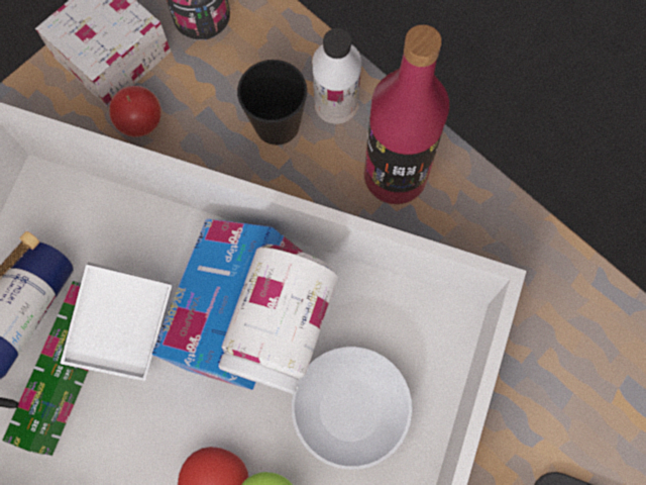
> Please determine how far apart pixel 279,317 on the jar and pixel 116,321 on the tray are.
20.7 centimetres
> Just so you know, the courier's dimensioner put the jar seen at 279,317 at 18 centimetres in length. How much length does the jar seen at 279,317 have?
18 centimetres
